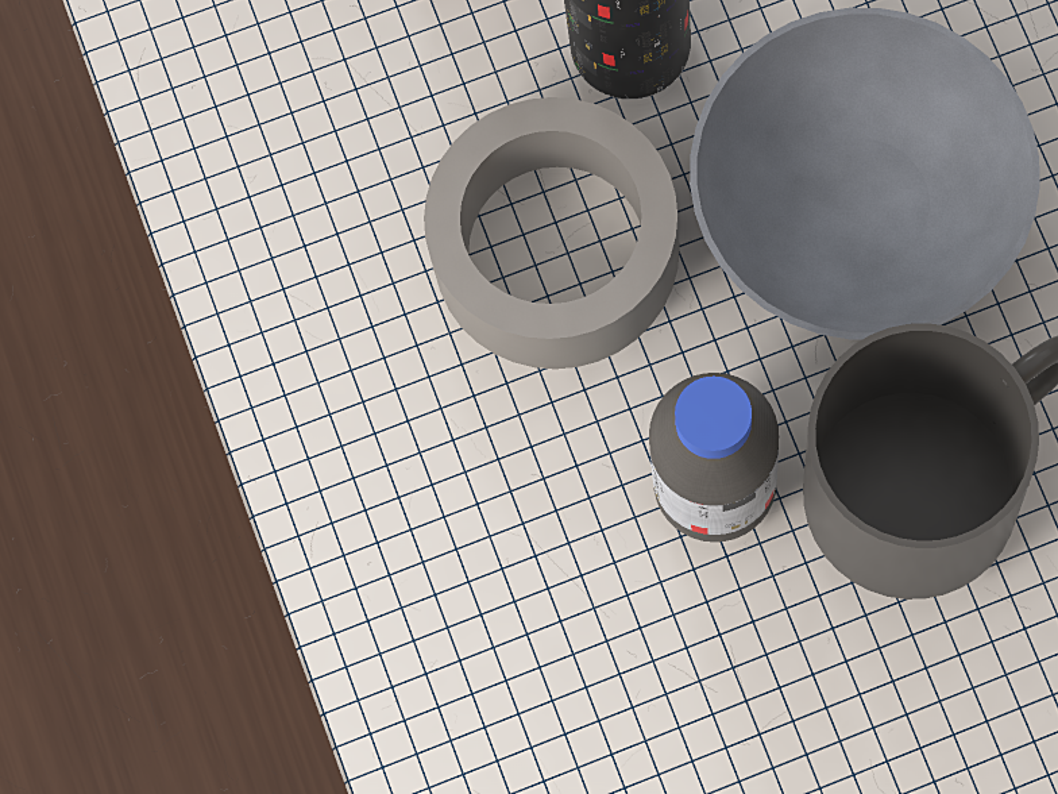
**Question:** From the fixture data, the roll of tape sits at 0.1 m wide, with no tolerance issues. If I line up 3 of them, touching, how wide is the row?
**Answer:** 0.3 m

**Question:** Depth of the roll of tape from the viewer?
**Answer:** 1.37 m

